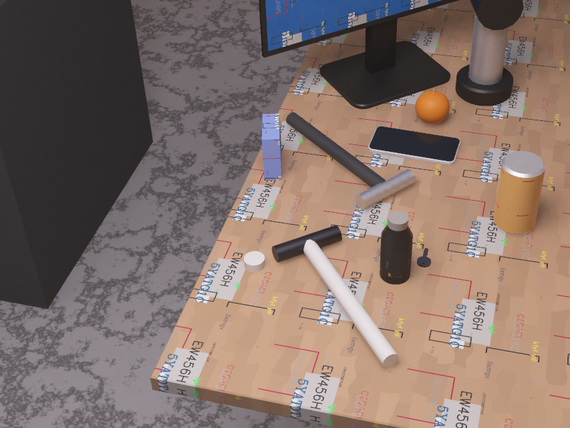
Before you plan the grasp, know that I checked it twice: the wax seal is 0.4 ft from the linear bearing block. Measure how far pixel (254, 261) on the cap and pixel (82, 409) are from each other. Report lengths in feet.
3.7
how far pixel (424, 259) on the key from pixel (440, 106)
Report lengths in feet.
1.2
